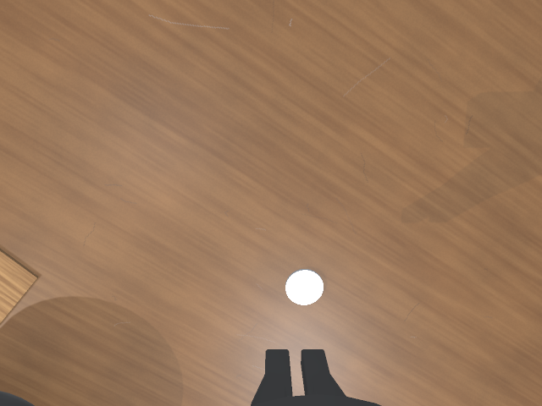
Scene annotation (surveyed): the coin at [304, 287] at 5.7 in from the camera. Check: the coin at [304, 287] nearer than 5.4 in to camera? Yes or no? No.
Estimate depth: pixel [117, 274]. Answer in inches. Roughly 5.7 in.
